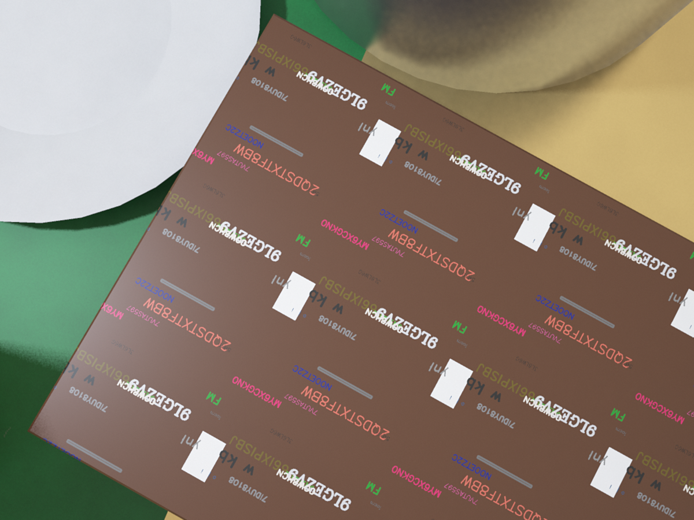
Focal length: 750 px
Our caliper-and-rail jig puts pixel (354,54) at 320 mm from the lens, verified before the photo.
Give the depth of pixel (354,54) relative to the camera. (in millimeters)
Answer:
320 mm
